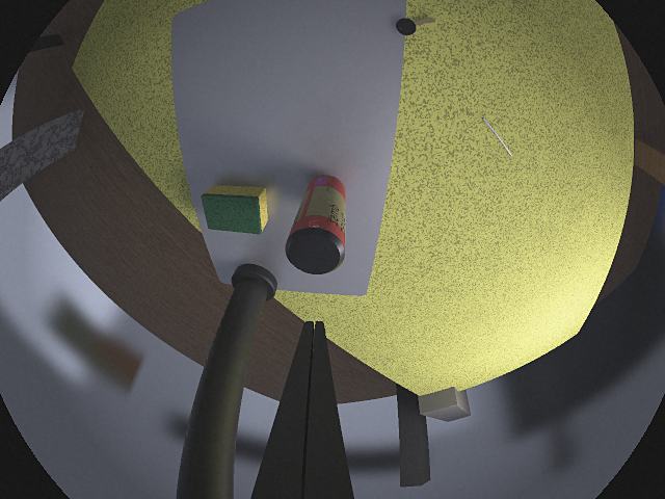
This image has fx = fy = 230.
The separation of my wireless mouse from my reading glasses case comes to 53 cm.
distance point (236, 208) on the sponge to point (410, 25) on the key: 31.7 cm.
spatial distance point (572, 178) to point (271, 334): 266 cm.
